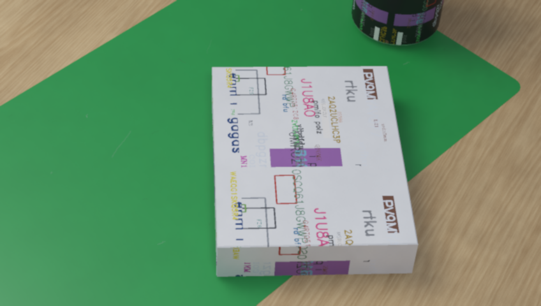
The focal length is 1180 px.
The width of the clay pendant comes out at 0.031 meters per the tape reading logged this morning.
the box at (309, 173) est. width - 0.134 meters
